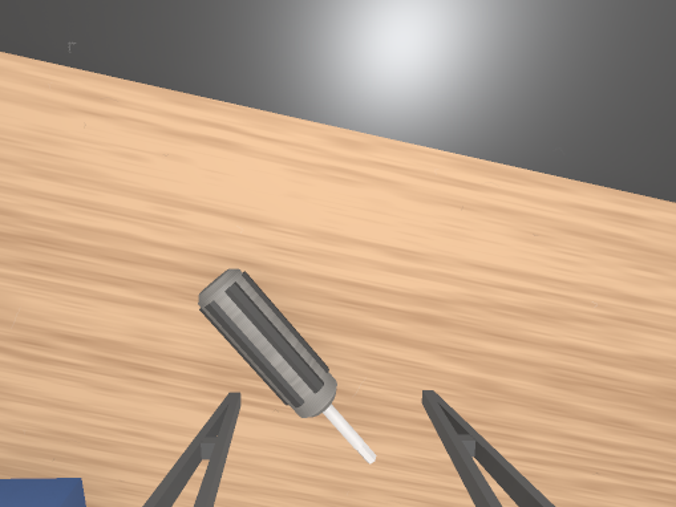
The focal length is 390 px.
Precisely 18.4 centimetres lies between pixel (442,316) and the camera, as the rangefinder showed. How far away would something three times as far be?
55.2 centimetres.
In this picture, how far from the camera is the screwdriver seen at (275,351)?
15.7 centimetres.
